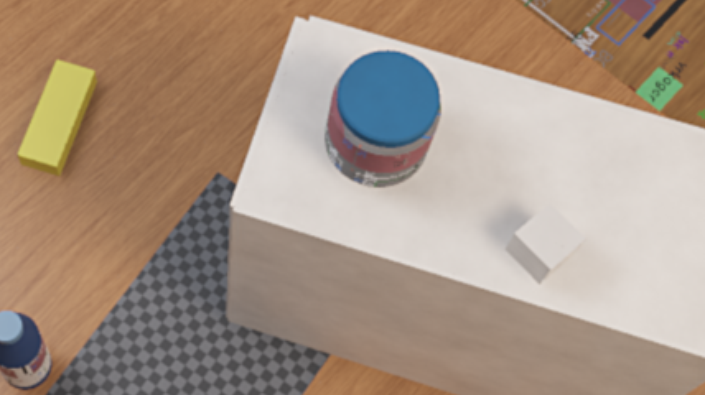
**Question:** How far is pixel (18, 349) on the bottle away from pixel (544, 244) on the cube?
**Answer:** 526 mm

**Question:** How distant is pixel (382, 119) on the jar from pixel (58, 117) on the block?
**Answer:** 547 mm

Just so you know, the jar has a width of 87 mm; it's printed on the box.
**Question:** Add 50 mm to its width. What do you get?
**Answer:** 137 mm

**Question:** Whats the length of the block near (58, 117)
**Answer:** 131 mm

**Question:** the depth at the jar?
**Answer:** 1049 mm

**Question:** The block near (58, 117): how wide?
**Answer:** 51 mm

